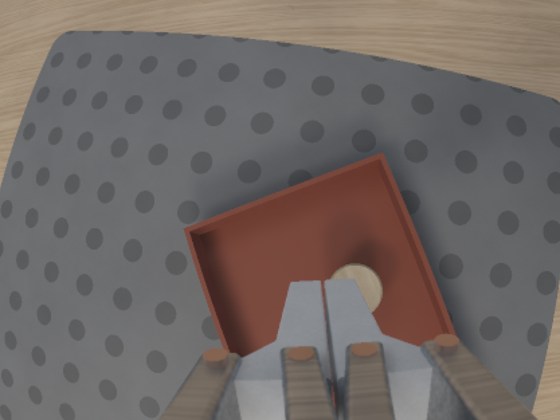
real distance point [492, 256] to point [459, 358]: 16 centimeters
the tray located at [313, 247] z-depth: 21 centimeters
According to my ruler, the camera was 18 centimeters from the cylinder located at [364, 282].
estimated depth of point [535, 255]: 19 centimeters
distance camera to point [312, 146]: 22 centimeters
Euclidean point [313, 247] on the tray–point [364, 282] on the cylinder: 4 centimeters
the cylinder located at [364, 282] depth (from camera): 18 centimeters
